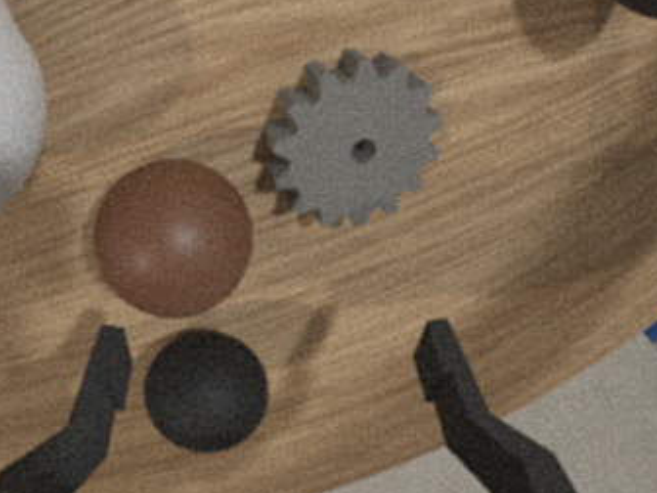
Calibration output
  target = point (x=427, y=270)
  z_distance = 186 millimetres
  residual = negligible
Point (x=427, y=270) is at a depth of 186 millimetres.
